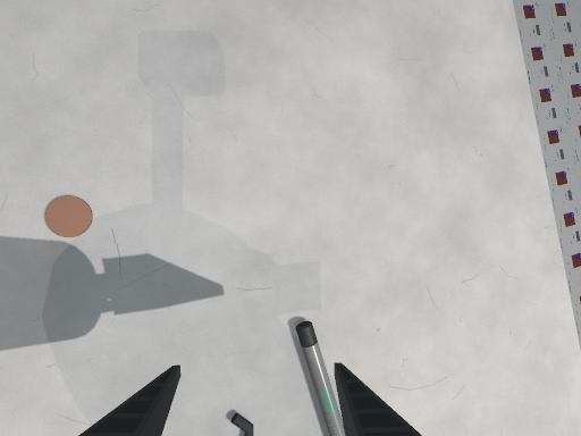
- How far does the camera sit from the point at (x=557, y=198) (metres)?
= 1.514
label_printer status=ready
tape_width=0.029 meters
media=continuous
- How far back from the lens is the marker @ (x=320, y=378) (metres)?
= 0.231
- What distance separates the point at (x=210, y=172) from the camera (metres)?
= 0.228
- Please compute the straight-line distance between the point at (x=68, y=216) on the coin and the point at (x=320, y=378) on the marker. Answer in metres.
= 0.179
